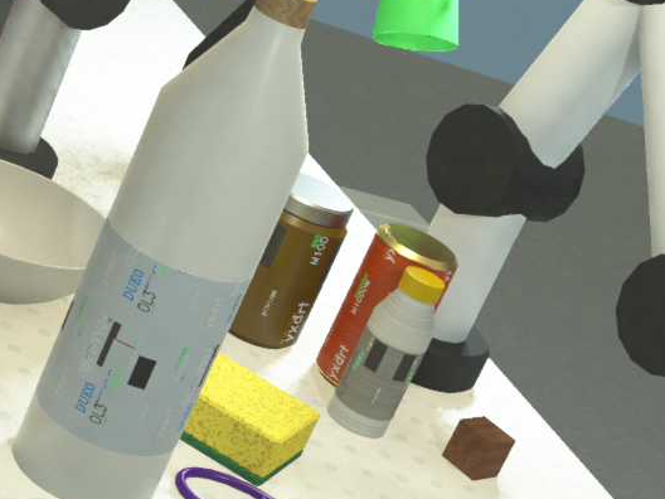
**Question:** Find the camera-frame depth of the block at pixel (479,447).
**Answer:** 1215mm

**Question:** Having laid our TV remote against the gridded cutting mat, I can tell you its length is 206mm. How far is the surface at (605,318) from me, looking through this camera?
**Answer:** 4484mm

